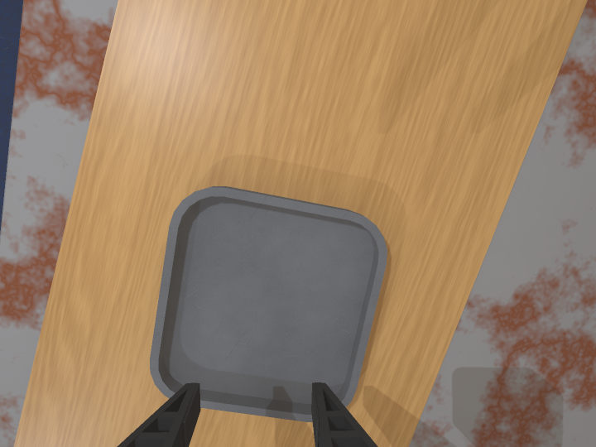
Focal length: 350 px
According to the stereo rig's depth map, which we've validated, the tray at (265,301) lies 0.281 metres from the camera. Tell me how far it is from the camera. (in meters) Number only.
0.281
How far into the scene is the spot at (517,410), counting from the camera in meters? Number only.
0.317
